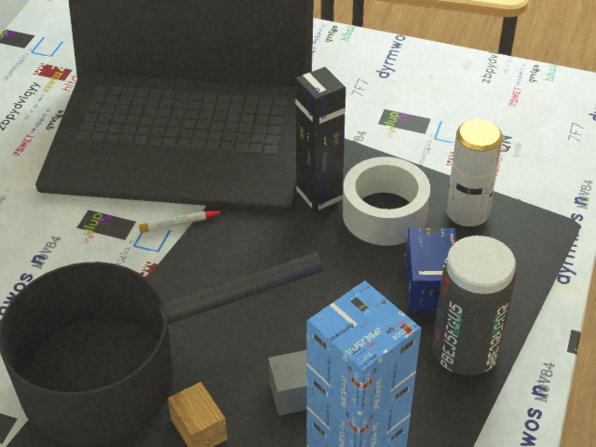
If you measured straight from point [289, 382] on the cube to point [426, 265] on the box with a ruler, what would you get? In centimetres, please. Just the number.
21.1
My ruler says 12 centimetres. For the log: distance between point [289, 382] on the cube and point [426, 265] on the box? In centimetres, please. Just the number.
12
